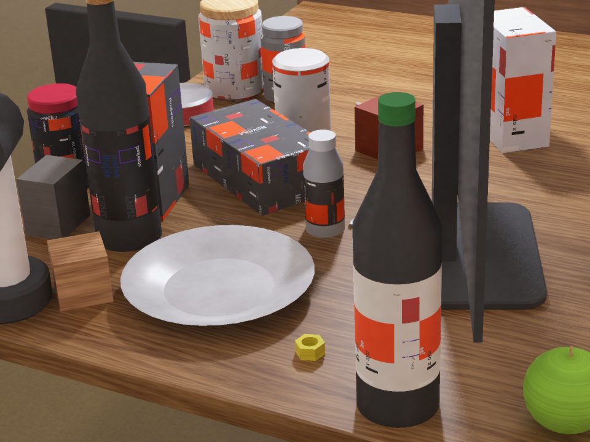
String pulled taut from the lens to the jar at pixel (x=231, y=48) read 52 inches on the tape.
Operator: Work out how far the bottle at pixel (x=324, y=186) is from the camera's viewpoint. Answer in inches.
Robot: 42 inches from the camera.
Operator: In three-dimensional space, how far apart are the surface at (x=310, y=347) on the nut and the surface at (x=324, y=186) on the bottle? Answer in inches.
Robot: It comes to 7 inches.
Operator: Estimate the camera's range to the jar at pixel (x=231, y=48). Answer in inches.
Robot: No need to estimate: it's 52 inches.
